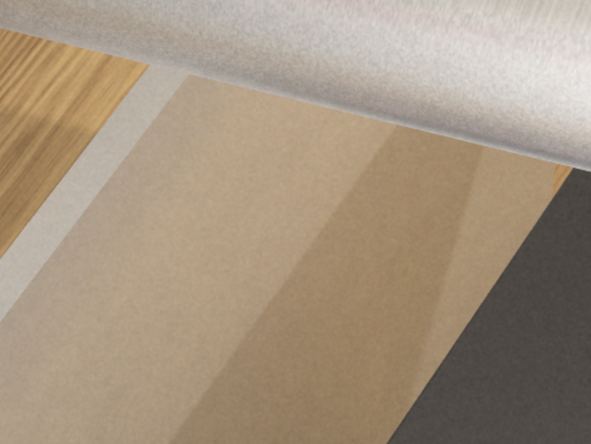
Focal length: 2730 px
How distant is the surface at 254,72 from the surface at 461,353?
60.9 centimetres.

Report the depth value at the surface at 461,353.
158.5 centimetres.

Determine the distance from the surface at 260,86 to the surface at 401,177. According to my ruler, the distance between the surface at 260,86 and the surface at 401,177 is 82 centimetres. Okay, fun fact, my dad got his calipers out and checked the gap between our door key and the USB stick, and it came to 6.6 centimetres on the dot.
82 centimetres.

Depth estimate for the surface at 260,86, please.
97.6 centimetres.

